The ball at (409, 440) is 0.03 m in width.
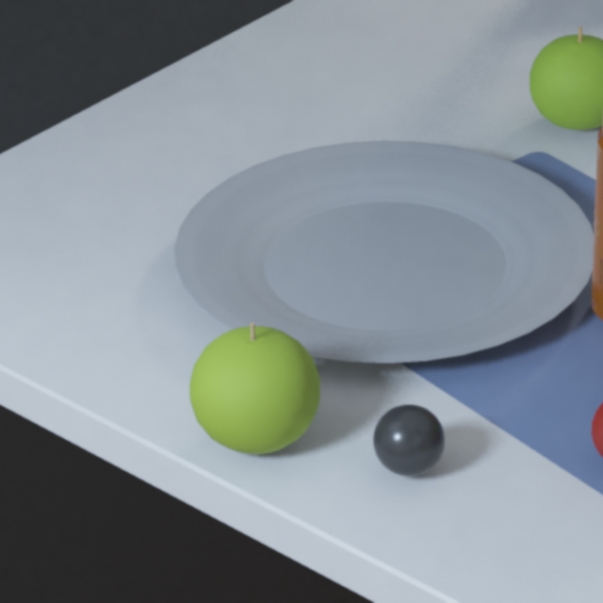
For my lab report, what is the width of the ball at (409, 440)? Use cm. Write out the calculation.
True span ≈ 3.0 cm, as given
Answer: 3.0 cm
